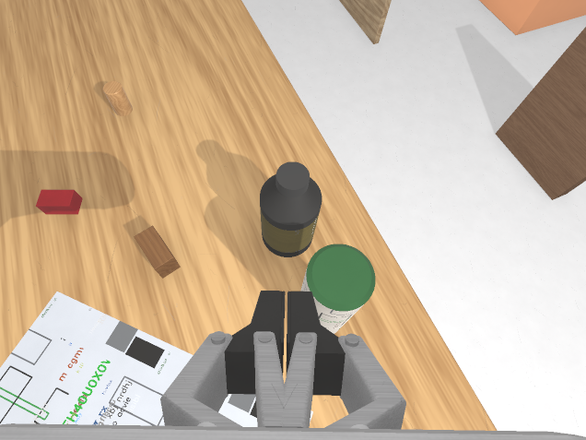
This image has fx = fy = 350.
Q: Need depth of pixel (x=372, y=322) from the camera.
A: 38.3 centimetres or so.
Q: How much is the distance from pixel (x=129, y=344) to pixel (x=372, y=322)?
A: The distance is about 25.5 centimetres.
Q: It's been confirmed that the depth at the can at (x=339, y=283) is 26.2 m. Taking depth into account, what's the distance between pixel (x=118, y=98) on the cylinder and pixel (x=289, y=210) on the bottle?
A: ~30.5 centimetres
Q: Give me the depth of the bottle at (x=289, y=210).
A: About 32.7 centimetres from the camera.
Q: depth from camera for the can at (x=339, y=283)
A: 26.2 m can't be right. It looks like about 26.2 centimetres.
